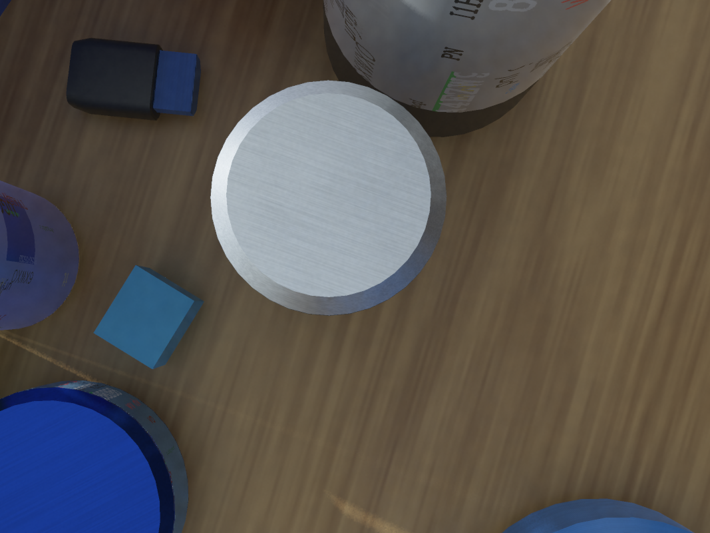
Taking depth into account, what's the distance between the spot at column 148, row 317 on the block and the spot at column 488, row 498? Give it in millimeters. Approx. 144 millimeters.
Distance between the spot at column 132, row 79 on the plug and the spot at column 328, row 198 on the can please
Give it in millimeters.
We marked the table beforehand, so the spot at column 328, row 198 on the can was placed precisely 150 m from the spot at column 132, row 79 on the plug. I think there's been a mix-up: it looks like 151 millimeters, not 150 m.
